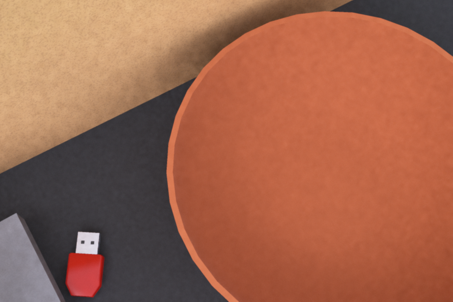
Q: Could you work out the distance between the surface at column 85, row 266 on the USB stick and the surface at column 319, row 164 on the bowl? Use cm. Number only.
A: 14.1
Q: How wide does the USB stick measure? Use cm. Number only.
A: 1.9
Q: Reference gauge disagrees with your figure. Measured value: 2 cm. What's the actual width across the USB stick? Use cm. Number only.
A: 2
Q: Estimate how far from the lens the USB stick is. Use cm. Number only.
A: 37.2
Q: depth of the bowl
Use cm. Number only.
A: 39.5
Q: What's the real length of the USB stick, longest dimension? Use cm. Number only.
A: 3.5
